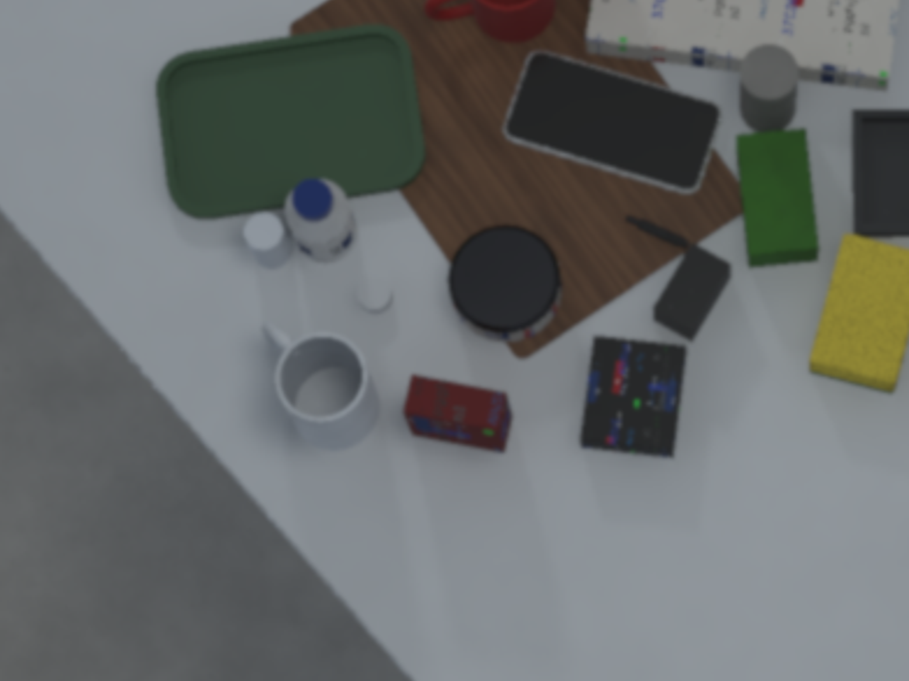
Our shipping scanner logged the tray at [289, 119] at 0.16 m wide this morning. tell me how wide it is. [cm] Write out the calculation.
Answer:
Real span = 16.0 cm (from the question)
There's nothing to calculate: the width is 16.0 cm.
